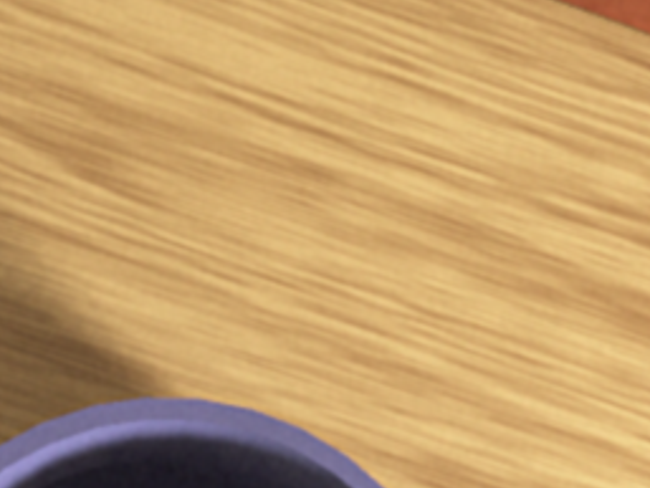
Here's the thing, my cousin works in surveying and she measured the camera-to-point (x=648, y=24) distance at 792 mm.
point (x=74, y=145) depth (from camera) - 207 mm
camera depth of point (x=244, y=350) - 205 mm
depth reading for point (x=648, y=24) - 792 mm
